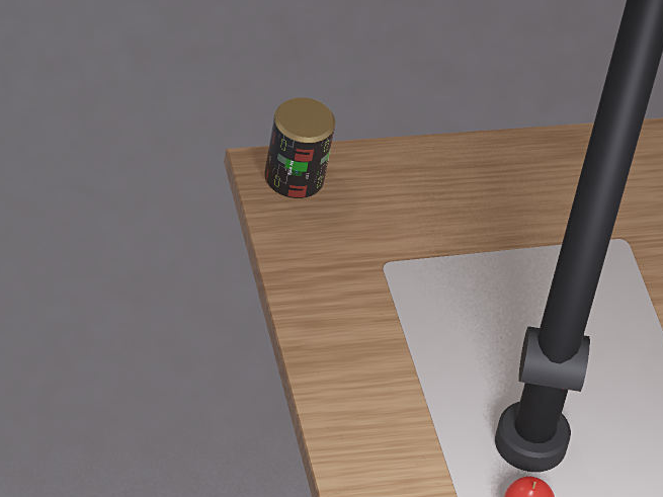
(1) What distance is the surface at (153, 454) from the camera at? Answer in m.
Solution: 5.22
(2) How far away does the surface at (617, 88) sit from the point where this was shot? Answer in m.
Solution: 3.66
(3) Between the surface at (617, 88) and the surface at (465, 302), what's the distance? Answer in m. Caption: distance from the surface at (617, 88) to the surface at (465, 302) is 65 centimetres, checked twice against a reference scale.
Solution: 0.65
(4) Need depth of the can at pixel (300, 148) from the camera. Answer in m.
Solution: 4.27
